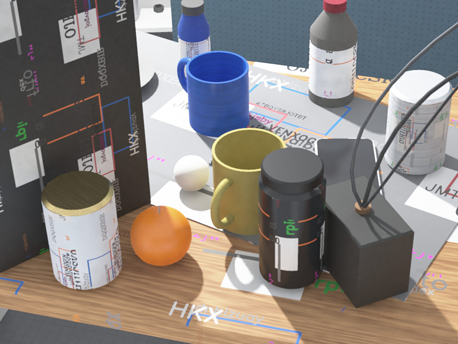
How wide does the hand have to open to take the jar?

2.7 inches

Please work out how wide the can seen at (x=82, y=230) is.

2.9 inches

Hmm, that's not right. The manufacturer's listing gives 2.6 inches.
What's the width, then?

2.6 inches

